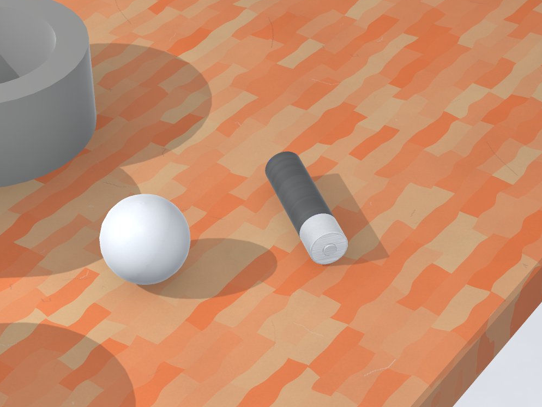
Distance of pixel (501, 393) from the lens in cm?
about 172.3 centimeters
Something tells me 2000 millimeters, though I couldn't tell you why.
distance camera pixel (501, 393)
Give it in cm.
about 172.3 centimeters
